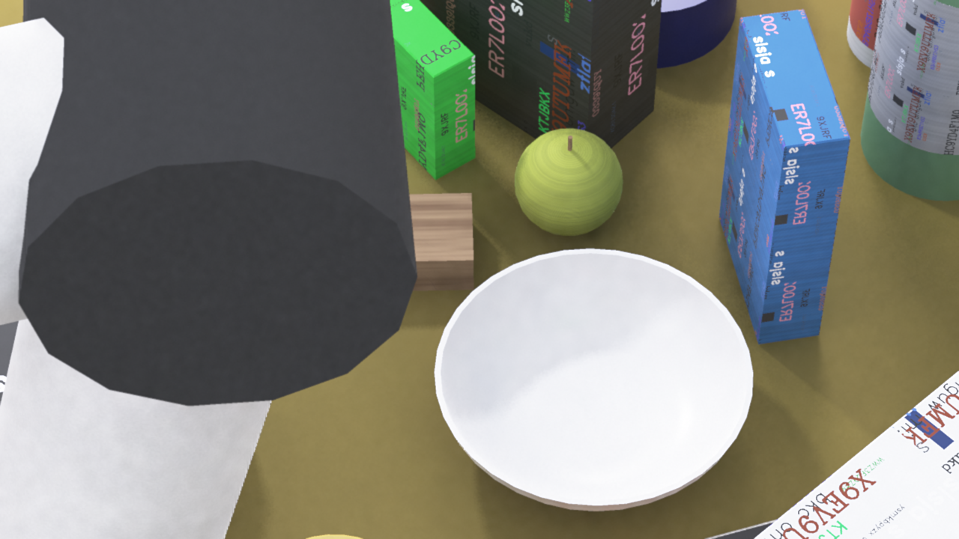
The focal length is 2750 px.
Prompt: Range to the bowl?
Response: Maybe 1.48 metres.

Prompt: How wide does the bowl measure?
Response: Somewhere near 0.16 metres.

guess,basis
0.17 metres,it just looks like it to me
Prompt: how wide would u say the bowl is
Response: My estimate is 0.16 metres.

